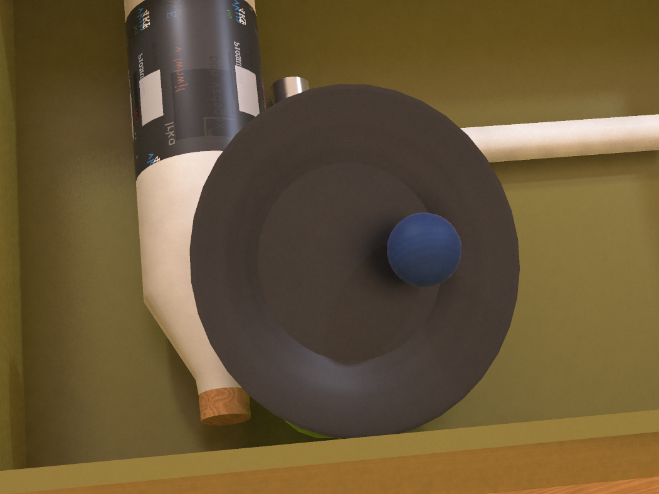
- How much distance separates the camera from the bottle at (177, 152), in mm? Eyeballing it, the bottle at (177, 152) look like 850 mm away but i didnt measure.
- Around 719 mm
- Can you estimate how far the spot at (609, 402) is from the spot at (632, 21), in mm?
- Around 294 mm
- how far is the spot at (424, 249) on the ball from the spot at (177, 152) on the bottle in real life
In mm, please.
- Around 166 mm
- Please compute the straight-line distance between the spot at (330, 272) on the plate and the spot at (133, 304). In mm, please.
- Around 156 mm
